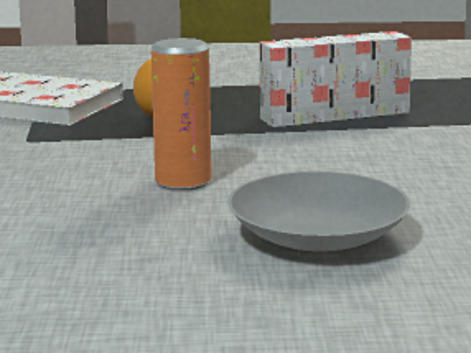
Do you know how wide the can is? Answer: roughly 5.1 centimeters
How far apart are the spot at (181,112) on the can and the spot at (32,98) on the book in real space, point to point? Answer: roughly 33 centimeters
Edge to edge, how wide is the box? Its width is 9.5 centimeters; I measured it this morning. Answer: 9.5 centimeters
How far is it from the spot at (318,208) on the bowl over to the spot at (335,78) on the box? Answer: roughly 29.3 centimeters
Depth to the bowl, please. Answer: roughly 87.6 centimeters
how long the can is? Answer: roughly 13.9 centimeters
